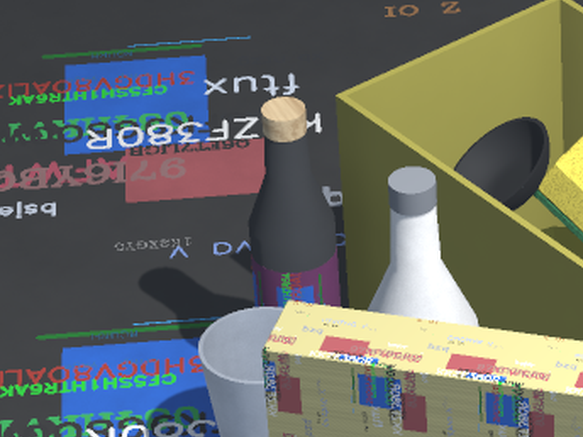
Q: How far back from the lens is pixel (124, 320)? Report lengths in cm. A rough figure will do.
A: 270 cm
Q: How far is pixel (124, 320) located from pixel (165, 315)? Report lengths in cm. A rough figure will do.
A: 3 cm
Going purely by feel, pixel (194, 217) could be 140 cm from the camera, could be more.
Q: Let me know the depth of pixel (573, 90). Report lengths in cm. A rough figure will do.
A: 264 cm
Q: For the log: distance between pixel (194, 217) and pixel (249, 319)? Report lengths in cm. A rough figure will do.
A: 28 cm
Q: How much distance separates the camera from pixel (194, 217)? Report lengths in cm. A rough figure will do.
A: 280 cm
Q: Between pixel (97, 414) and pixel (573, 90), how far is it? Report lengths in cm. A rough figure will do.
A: 41 cm
